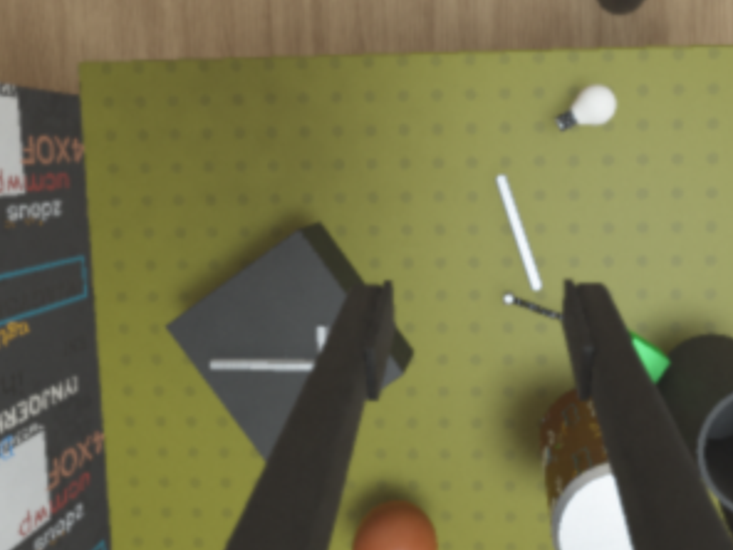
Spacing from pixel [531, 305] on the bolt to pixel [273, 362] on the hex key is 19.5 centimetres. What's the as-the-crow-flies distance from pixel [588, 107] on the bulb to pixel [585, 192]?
6.8 centimetres.
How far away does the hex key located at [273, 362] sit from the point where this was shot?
45.3 centimetres.
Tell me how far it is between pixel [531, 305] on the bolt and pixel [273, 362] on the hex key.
19.5 centimetres.
